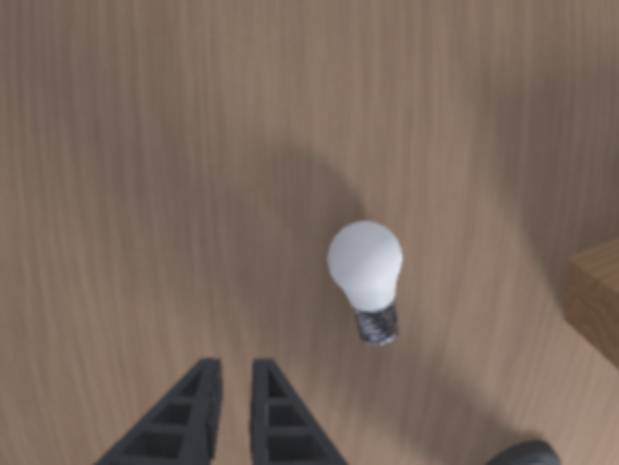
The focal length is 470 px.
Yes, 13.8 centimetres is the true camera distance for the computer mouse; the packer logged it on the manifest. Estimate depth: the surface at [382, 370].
32.4 centimetres or so.
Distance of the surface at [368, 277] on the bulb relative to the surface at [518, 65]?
Looks like 16.2 centimetres.
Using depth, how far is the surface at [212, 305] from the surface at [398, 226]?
12.8 centimetres
